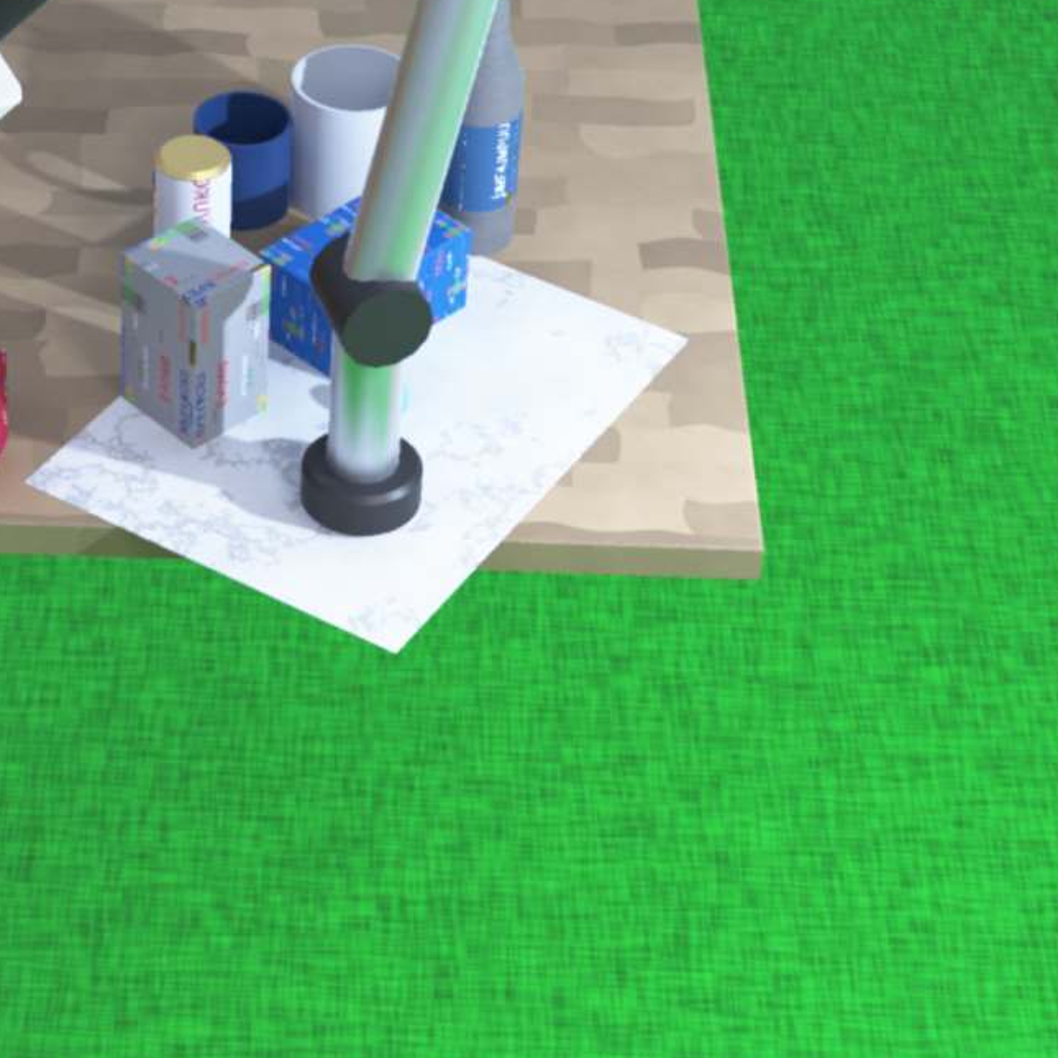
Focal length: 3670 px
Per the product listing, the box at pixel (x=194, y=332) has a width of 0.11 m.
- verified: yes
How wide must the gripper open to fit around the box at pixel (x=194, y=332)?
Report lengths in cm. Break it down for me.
Real size ≈ 11.0 cm, as given
There's nothing to calculate: the width is 11.0 cm.
